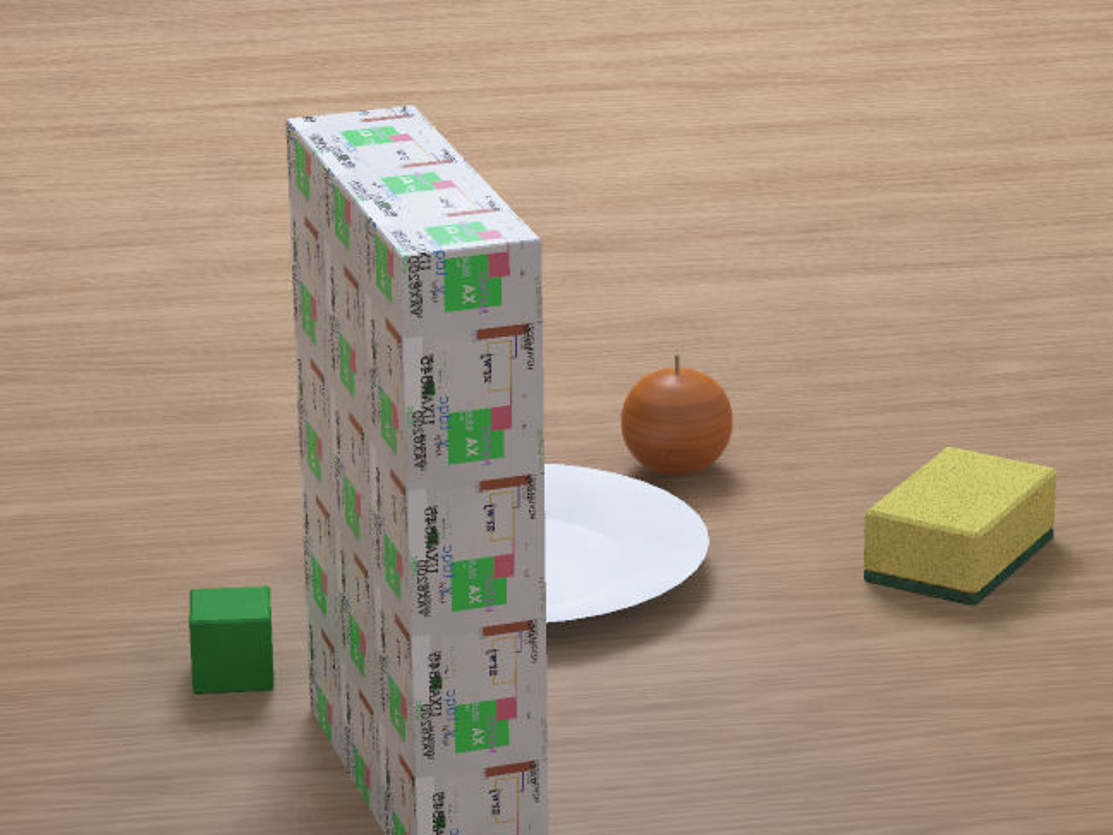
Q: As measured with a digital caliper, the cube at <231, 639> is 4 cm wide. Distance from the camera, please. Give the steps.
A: Actual size ≈ 4.0 cm (from the question)
Edges: (191, 641), (272, 638)
Size in pixels = √((272 − 191)² + (641 − 638)²) = 81 px
Focal length ≈ 3830 px
Distance from the camera = focal length × actual size ÷ size in pixels = 3830 × 4.0 ÷ 81 = 189.1 cm
